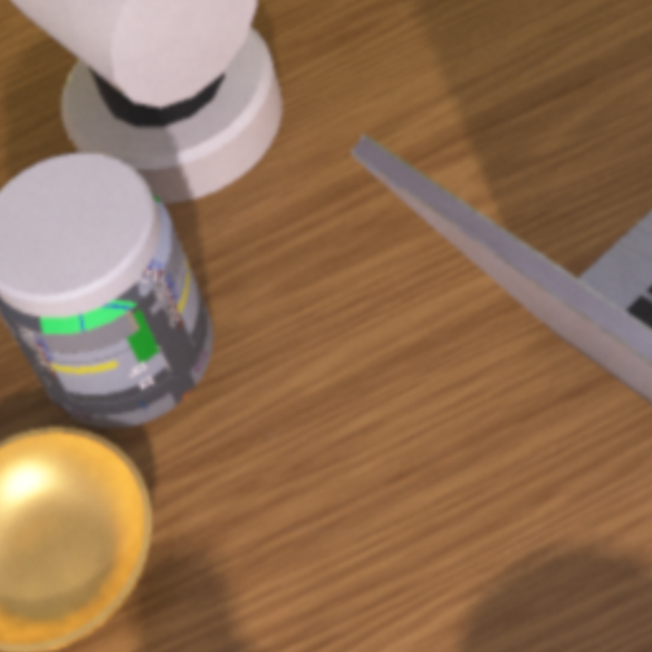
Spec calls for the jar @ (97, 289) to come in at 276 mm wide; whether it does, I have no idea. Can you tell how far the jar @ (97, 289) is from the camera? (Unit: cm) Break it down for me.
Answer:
Real size ≈ 7.7 cm
Endpoints: (12, 333), (181, 248)
Size in pixels = √((181 - 12)² + (333 - 248)²) = 189 px
Focal length ≈ 1410 px
Distance from the camera = focal length × real size / size in pixels = 1410 × 7.7 / 189 = 57.4 cm
